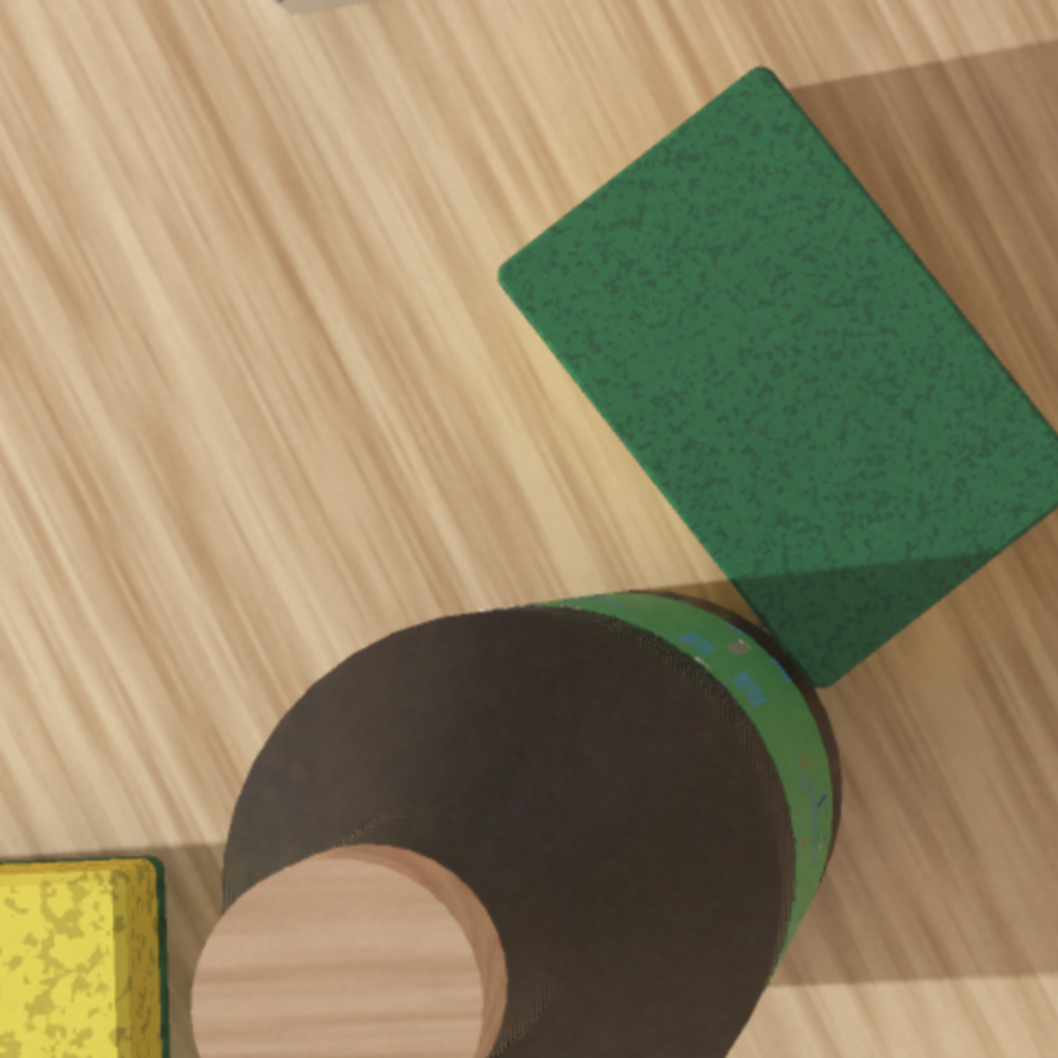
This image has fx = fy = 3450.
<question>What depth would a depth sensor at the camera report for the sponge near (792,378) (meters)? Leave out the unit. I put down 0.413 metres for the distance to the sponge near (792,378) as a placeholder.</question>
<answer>0.621</answer>
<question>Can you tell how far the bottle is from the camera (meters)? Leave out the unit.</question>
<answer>0.394</answer>
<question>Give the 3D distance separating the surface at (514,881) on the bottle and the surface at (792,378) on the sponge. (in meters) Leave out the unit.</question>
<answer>0.234</answer>
